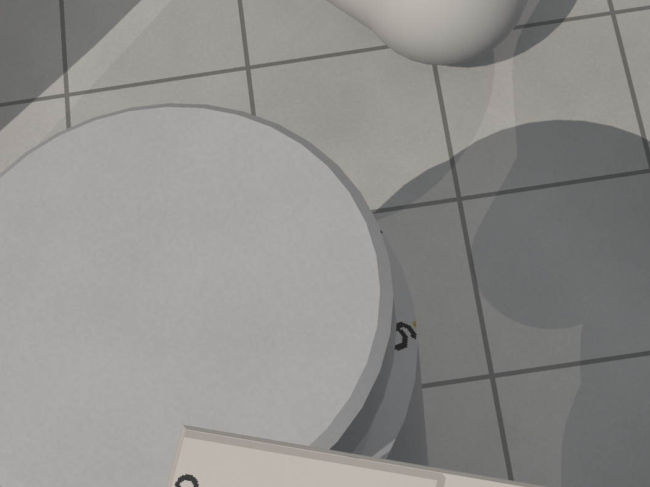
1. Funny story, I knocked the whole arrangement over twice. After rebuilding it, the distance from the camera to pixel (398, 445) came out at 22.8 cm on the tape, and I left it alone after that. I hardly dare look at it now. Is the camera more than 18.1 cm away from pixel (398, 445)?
Yes.
